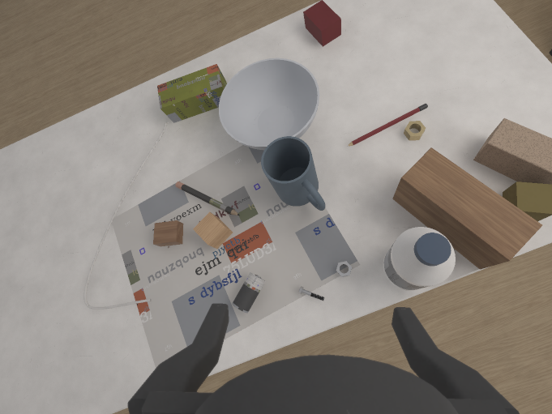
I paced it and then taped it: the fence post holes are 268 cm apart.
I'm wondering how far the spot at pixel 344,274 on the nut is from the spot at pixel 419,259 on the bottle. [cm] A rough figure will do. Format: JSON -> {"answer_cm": 14}
